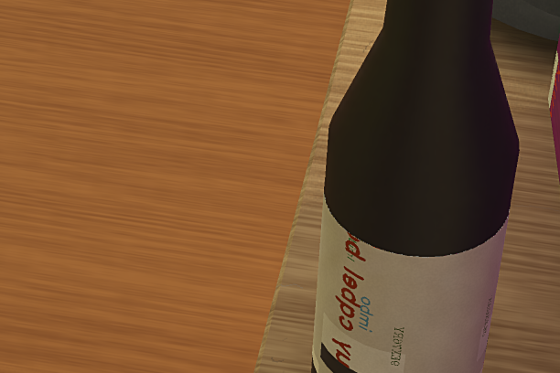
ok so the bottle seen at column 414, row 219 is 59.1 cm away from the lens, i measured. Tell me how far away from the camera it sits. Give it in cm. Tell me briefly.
It's 59.1 cm, as stated.
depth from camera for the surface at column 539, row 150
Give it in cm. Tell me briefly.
86.4 cm.
